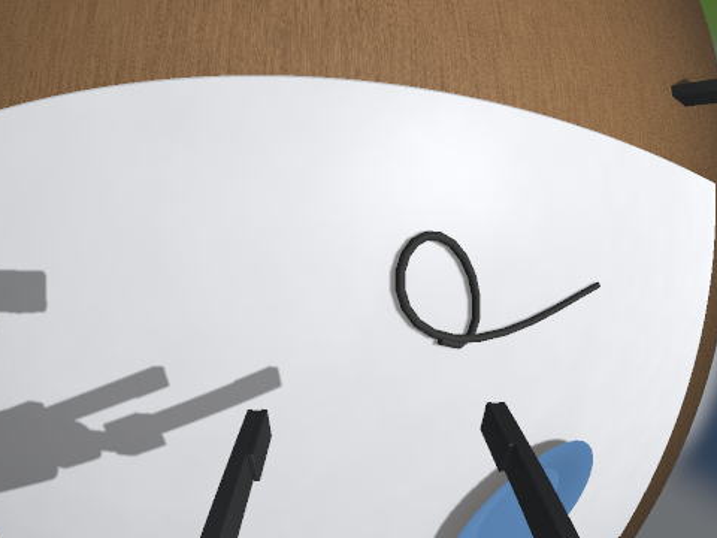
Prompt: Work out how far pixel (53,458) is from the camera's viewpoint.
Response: 0.163 m

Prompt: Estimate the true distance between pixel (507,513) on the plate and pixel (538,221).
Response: 0.311 m

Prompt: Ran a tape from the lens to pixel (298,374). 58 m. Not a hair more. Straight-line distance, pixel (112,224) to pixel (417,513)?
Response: 0.327 m

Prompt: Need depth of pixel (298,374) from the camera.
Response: It looks closer to 0.211 m, so I'd double-check that 58 m.

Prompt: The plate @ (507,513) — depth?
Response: 0.307 m

